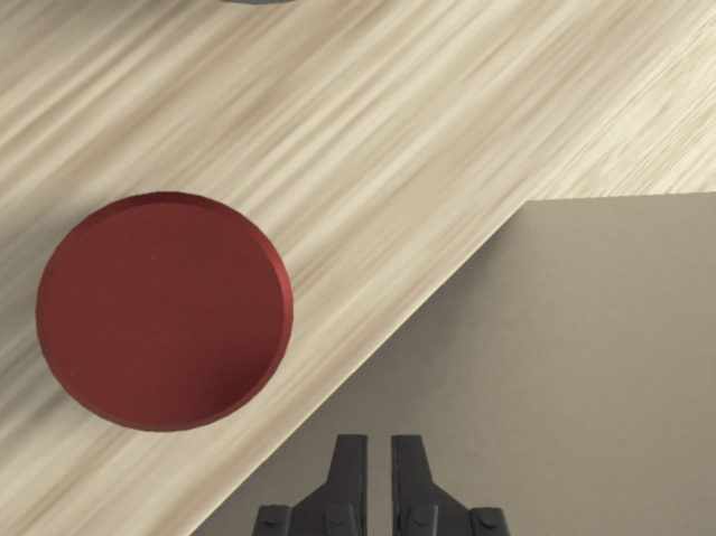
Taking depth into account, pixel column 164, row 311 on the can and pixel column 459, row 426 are 60 centimeters apart.
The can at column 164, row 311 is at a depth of 18.1 centimeters.
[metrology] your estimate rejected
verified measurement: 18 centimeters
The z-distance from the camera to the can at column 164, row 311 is 18 centimeters.
